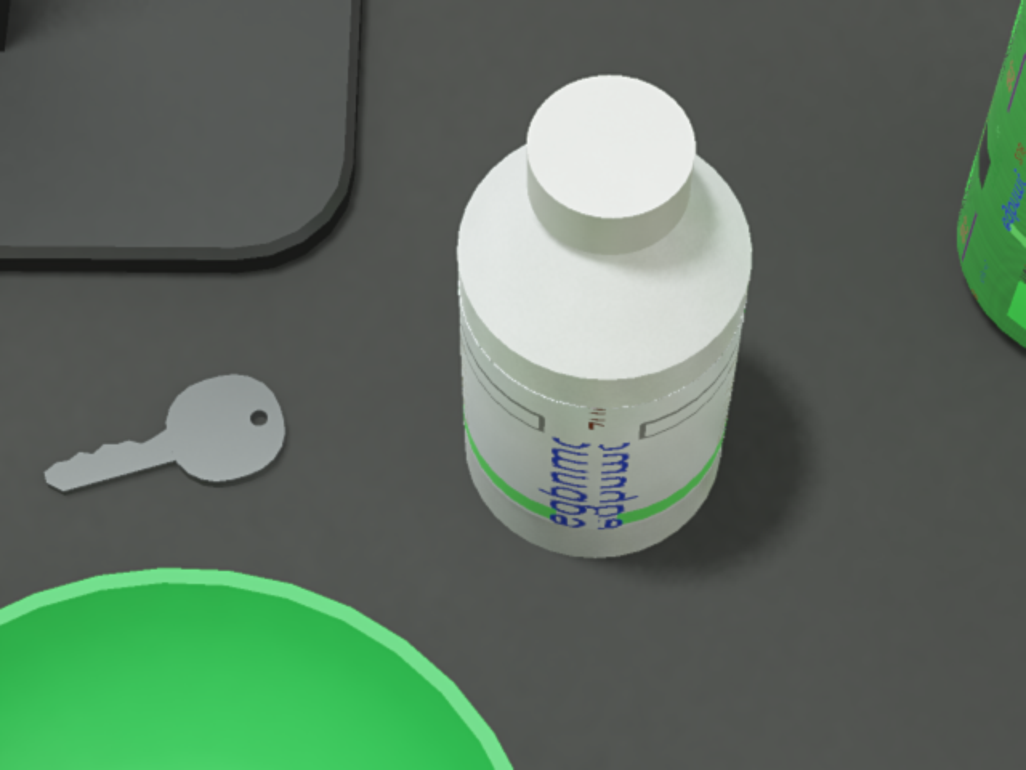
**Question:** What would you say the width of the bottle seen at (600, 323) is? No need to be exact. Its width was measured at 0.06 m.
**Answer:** 0.06 m

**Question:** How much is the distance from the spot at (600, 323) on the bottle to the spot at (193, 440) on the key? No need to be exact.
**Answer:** About 0.14 m

